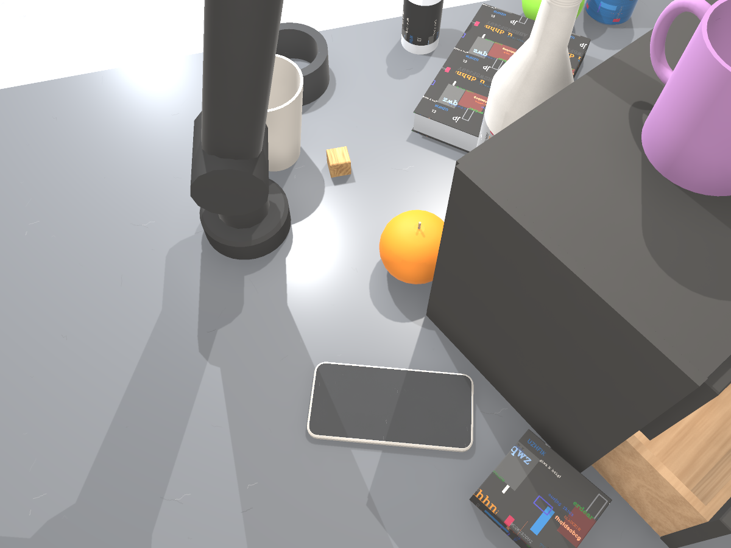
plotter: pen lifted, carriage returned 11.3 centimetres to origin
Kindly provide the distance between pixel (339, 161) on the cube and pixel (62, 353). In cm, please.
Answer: around 36 centimetres
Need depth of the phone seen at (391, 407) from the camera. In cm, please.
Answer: around 61.6 centimetres
